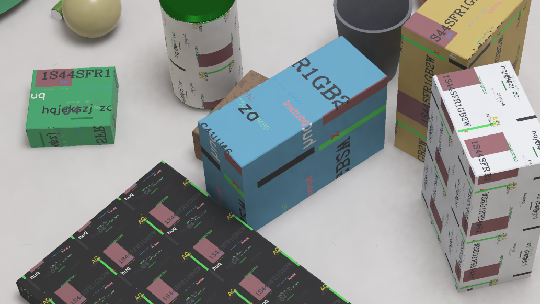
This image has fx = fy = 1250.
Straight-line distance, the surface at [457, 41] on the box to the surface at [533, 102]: 18.9 centimetres.
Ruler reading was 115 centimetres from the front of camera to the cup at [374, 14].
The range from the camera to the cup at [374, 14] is 115 centimetres.
